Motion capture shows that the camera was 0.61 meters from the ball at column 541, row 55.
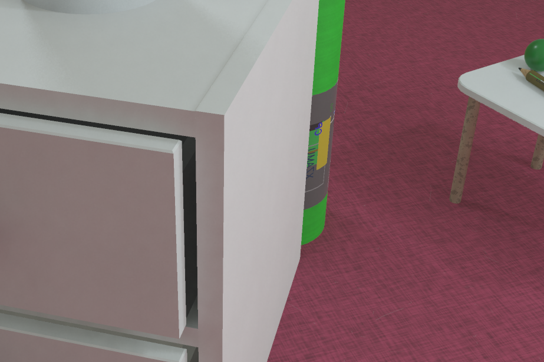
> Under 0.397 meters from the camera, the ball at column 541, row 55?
Nope
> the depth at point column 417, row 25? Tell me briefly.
The distance from the camera to point column 417, row 25 is 0.977 meters.
